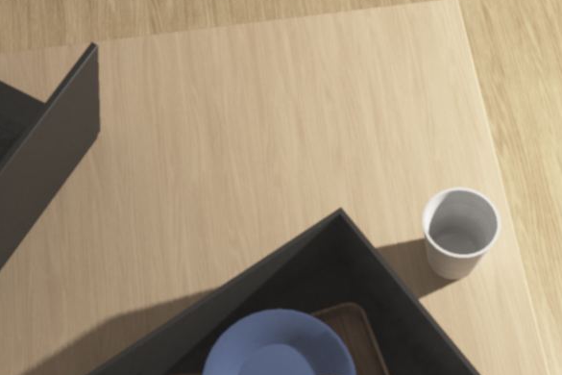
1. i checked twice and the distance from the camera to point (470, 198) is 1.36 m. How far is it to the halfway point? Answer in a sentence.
That comes to 0.68 m.
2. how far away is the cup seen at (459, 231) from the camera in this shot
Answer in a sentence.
It's 1.41 m away.
